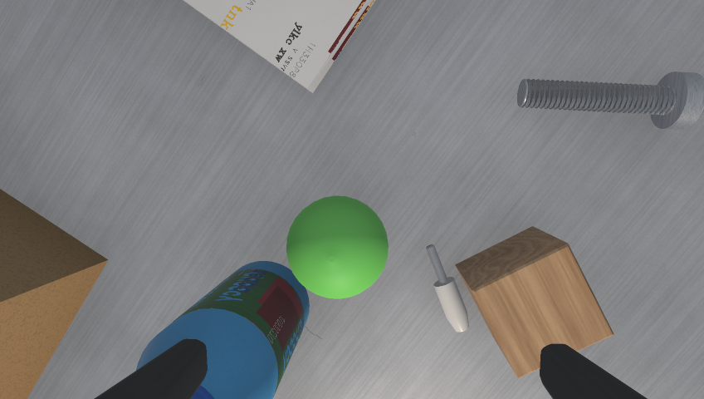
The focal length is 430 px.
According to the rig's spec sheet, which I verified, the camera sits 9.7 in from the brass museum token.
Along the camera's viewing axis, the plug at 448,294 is 7.6 in out.
